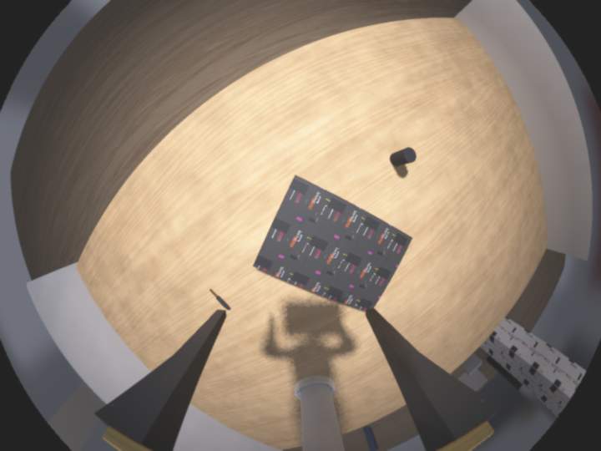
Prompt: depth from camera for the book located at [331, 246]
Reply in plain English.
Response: The depth at the book located at [331, 246] is 26.9 centimeters.

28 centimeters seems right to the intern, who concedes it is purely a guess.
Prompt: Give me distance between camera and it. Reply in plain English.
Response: The camera sees the book located at [331, 246] at a depth of 26.9 centimeters.

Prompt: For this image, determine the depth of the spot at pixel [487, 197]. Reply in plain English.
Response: The distance from the camera to the spot at pixel [487, 197] is 30.4 centimeters.

